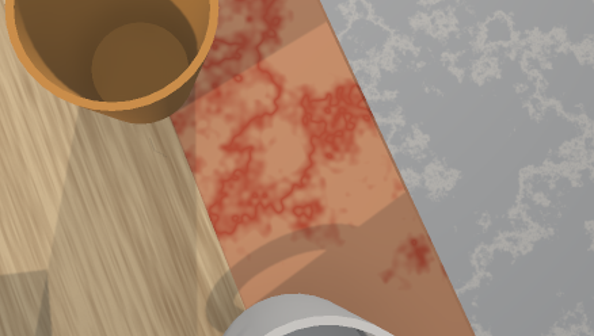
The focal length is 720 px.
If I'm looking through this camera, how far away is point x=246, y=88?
Roughly 346 millimeters.
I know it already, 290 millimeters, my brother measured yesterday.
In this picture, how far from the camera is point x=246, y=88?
290 millimeters.
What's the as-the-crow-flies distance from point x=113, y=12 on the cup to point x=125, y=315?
Roughly 116 millimeters.
